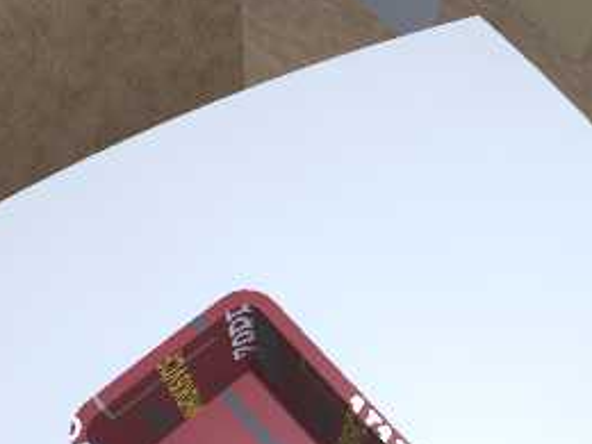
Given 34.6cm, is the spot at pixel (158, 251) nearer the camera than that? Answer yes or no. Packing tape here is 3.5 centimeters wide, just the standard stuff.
Yes
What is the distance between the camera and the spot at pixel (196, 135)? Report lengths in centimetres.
Roughly 27cm
